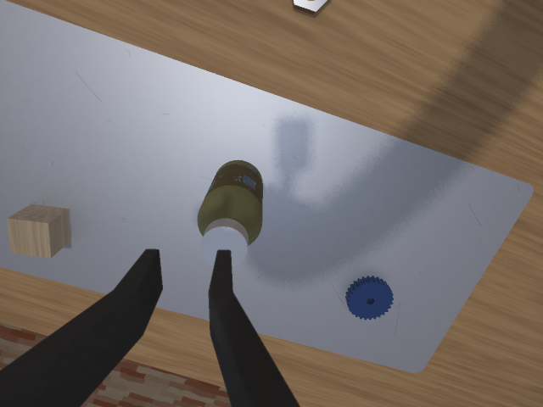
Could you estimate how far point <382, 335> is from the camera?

approximately 42.3 centimetres

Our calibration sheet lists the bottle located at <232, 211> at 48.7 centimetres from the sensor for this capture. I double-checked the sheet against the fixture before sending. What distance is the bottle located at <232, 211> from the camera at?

48.7 centimetres

